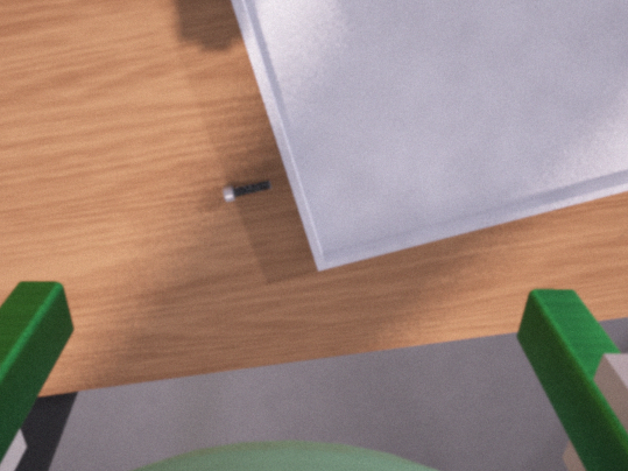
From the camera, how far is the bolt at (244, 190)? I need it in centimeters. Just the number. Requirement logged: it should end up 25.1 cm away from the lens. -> 20.6
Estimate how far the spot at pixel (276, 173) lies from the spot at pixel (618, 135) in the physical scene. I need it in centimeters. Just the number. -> 13
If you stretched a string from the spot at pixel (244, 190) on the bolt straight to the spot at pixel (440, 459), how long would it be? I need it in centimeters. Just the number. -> 180
